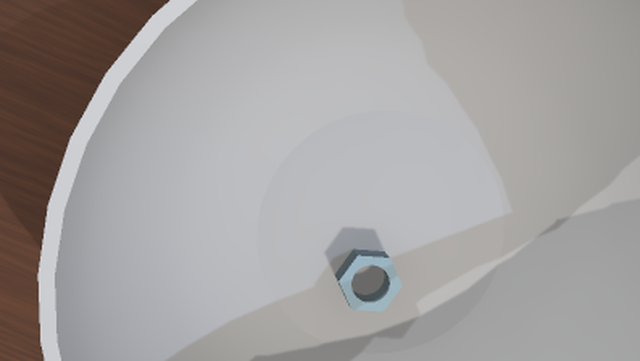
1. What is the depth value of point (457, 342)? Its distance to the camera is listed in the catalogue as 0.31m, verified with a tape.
0.31m
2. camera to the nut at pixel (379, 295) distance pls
0.3m
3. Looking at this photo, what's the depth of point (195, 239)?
0.29m
